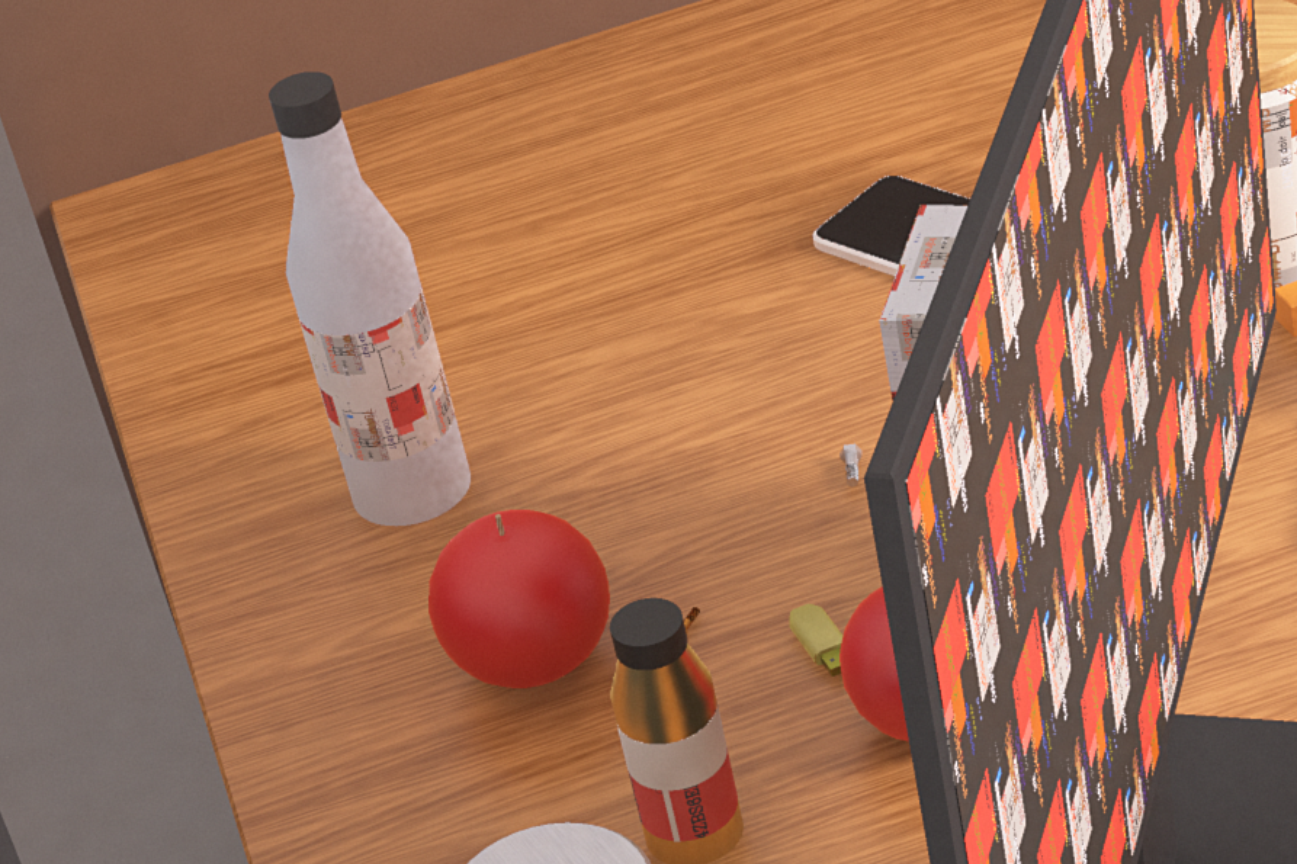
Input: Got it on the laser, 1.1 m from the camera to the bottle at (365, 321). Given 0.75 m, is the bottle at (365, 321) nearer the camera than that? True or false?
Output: False.
